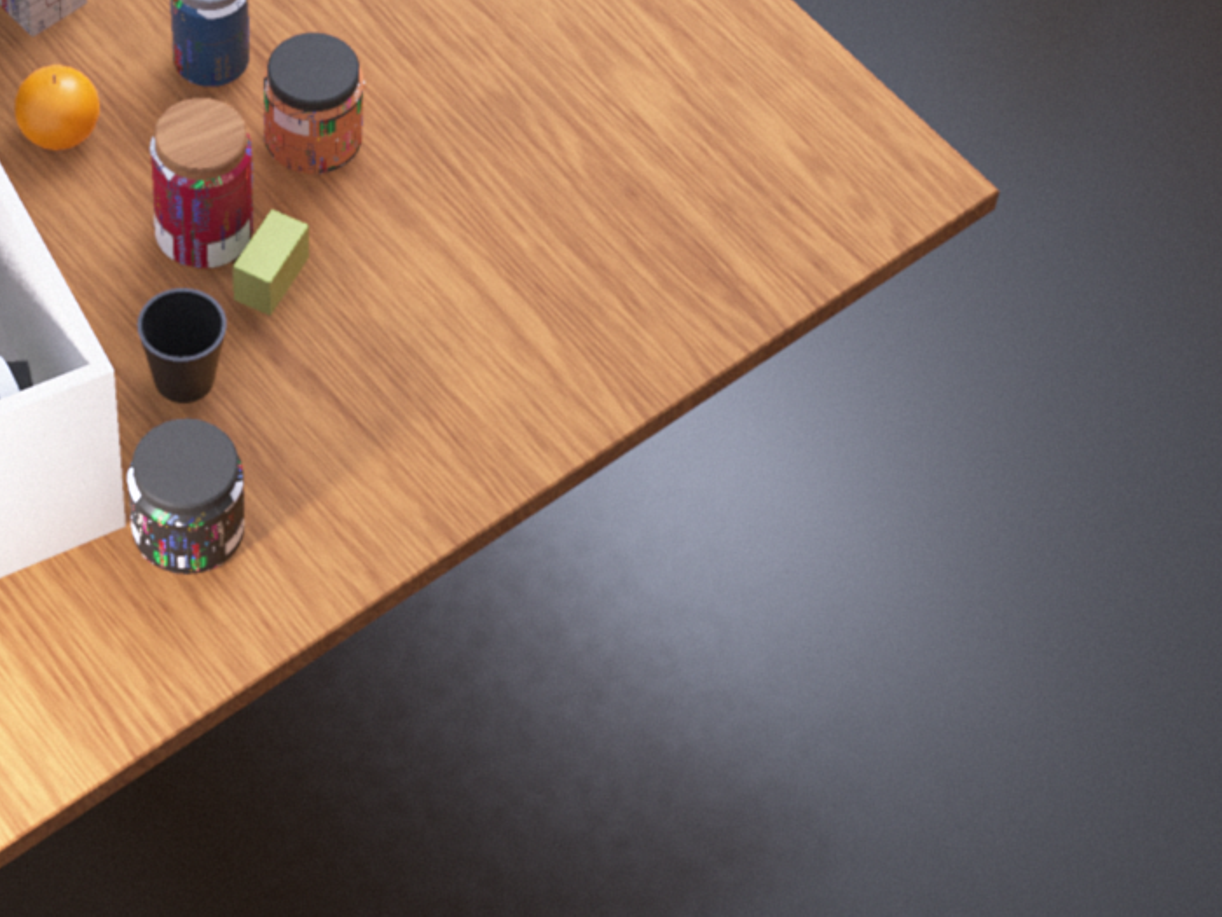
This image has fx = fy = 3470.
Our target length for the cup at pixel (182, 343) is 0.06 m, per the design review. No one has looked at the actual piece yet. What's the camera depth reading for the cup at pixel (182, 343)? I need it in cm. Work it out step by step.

True size ≈ 9.3 cm
Edge pixels: (182, 289), (182, 402)
Apparent size = 402 - 289 = 113 px
Distance = focal length * true size / apparent size = 3470 * 9.3 / 113 = 285.6 cm
